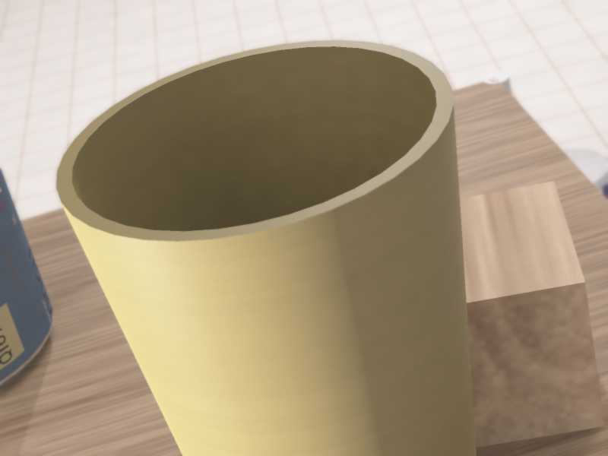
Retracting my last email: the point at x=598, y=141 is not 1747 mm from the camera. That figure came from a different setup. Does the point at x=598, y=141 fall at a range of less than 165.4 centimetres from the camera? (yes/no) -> Yes
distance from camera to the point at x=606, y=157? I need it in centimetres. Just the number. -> 112.9
